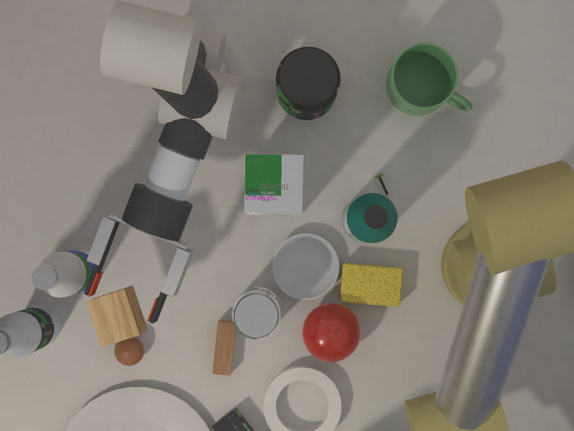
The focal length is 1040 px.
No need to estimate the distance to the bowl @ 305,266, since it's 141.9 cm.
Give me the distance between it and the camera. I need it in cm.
141.9 cm
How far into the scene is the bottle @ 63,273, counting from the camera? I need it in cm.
124.7 cm
